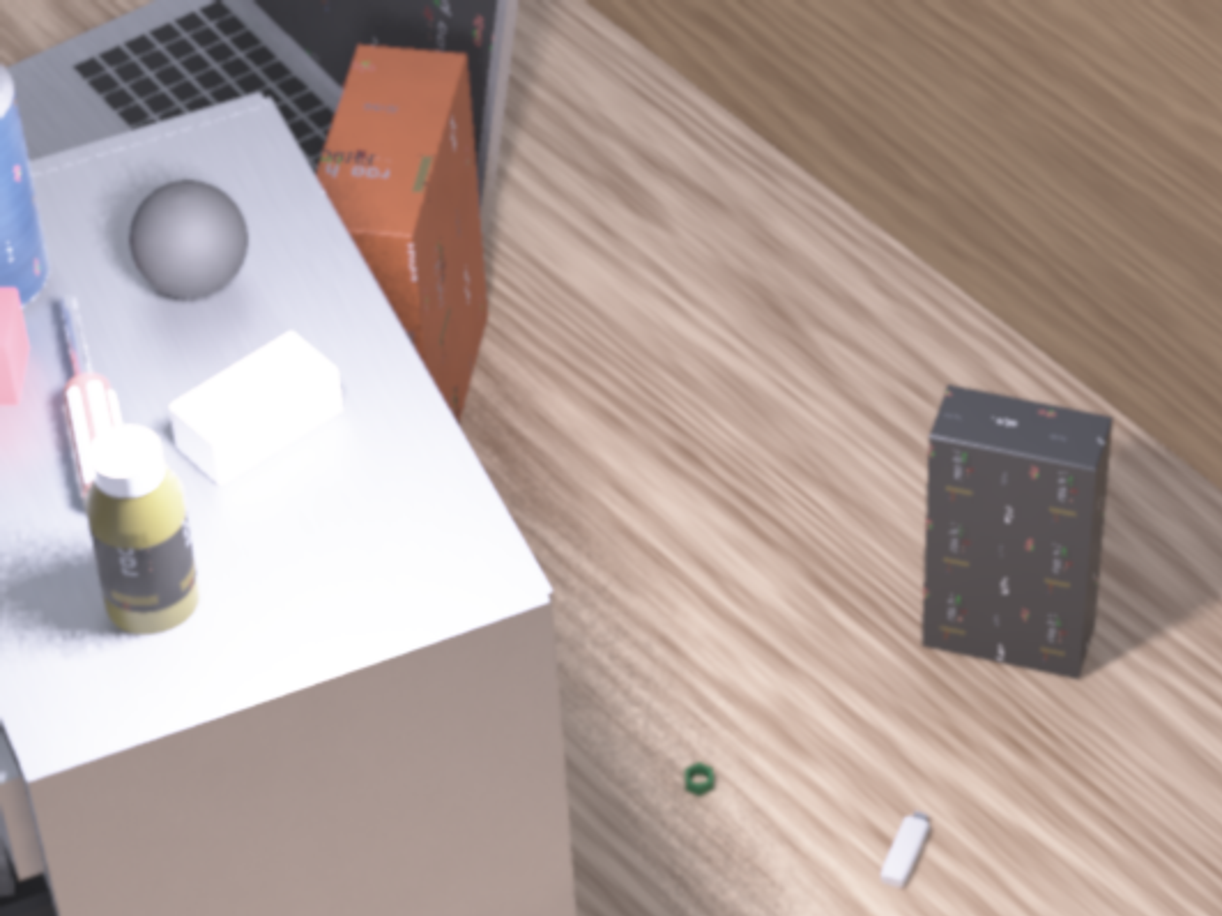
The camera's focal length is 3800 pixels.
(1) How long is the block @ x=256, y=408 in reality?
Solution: 0.08m
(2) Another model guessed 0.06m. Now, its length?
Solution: 0.08m
